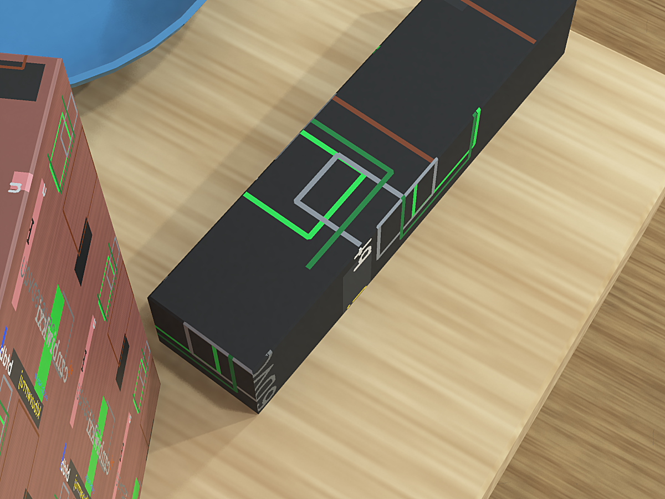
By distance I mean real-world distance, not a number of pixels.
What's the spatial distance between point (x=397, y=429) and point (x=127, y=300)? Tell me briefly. Around 4.6 inches, point to point.
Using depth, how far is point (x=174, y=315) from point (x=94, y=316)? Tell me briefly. About 3.5 inches.
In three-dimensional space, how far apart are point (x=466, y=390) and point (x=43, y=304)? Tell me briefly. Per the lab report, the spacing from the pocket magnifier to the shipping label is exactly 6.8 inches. My estimate is 8.2 inches.
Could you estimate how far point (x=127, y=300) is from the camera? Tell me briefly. Its depth is about 16.8 inches.
